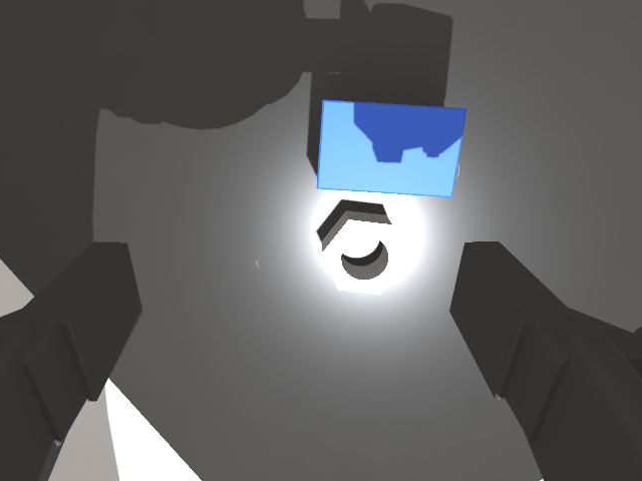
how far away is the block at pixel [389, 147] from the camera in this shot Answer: The block at pixel [389, 147] has a depth from the camera of 0.183 meters.
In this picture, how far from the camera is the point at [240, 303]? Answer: The z-distance from the camera to the point at [240, 303] is 0.242 meters.
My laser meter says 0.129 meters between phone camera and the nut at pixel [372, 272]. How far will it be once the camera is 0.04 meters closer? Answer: It works out to 0.089 meters.
